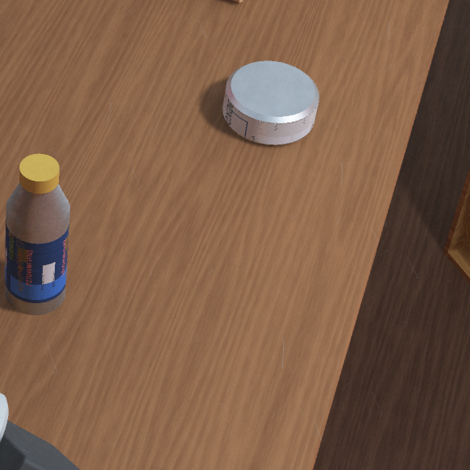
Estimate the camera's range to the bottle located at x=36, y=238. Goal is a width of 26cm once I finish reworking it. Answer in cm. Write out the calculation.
Actual size ≈ 4.8 cm
Edges: (6, 234), (68, 235)
Size in pixels = √((68 − 6)² + (235 − 234)²) = 62 px
Focal length ≈ 1530 px
Distance = focal length × actual size ÷ size in pixels = 1530 × 4.8 ÷ 62 = 118.5 cm
